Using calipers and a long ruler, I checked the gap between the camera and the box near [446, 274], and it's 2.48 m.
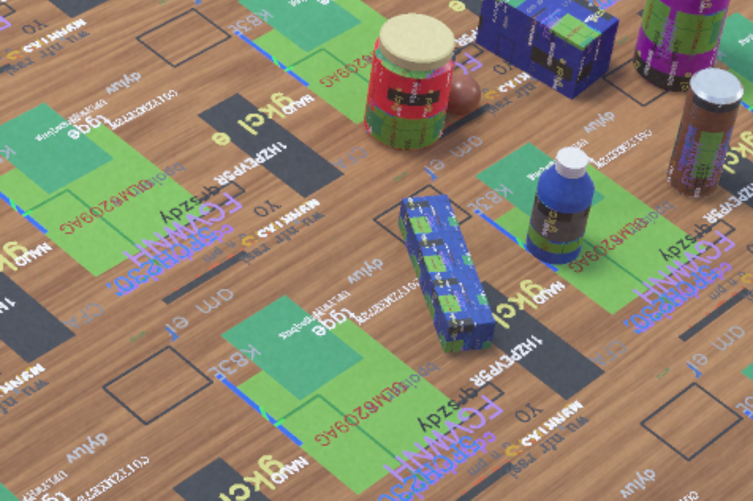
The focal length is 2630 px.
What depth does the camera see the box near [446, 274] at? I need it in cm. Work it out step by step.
Depth ~ 248.0 cm (from the question)
Answer: 248.0 cm
